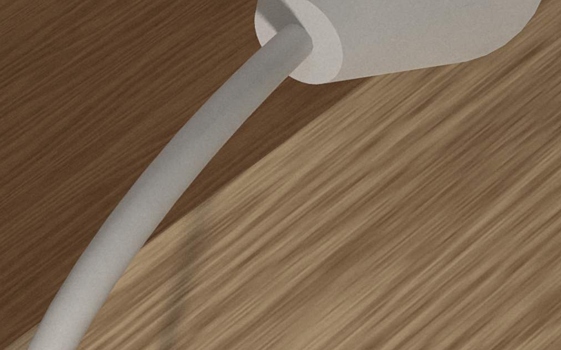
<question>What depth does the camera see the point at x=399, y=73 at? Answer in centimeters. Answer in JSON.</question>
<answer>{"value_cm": 69.3}</answer>
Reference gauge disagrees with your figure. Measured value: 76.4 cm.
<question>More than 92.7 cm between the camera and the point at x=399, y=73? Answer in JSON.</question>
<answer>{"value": false}</answer>
